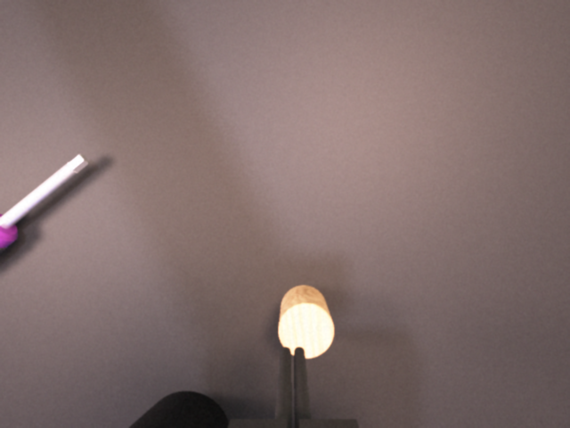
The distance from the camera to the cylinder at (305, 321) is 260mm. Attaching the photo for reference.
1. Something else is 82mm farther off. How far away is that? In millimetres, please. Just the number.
342
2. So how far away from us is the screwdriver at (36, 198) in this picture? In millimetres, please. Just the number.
300
